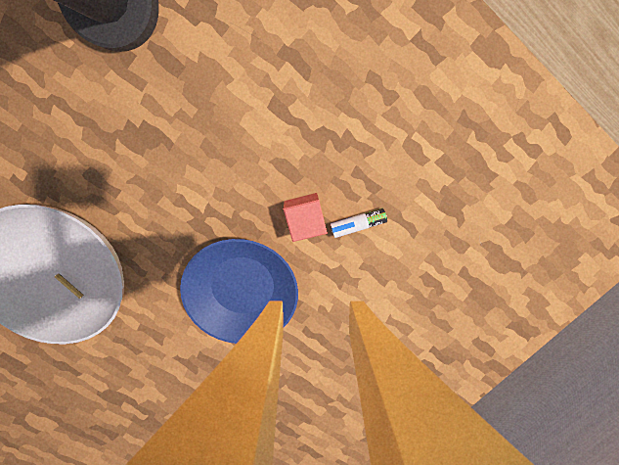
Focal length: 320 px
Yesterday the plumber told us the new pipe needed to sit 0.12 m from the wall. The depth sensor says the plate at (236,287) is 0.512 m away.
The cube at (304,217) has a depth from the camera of 0.432 m.
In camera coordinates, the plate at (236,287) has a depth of 0.512 m.
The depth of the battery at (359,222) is 0.466 m.
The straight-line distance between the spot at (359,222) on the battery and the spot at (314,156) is 0.116 m.
